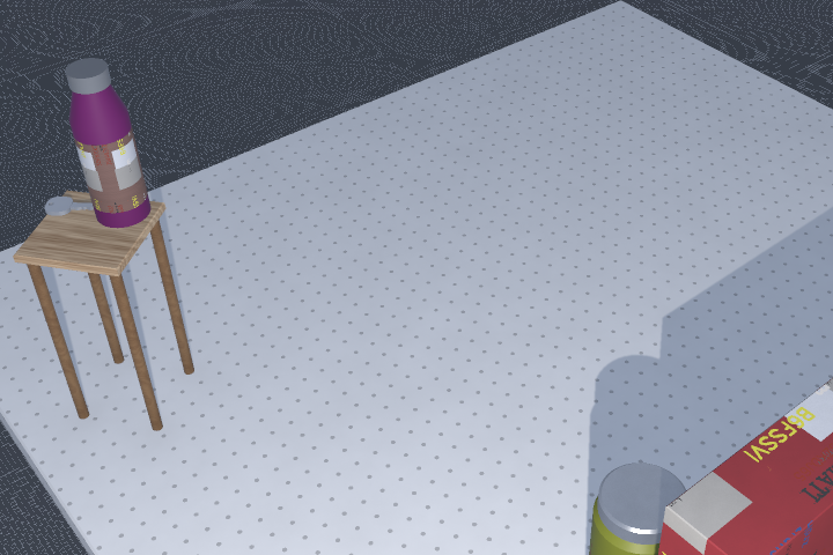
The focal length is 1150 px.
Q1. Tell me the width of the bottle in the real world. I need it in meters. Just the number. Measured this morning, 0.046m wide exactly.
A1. 0.046

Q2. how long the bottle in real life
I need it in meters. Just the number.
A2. 0.147

